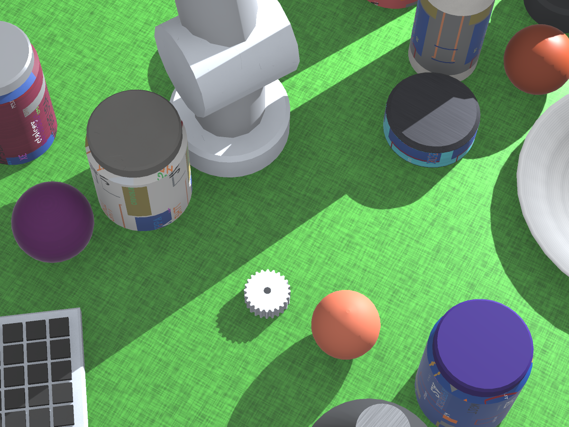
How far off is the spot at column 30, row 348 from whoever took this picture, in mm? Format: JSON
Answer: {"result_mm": 972}
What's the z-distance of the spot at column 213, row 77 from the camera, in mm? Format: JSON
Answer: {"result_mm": 939}
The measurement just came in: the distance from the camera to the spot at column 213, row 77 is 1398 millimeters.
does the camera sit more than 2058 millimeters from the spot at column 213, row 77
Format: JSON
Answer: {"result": false}
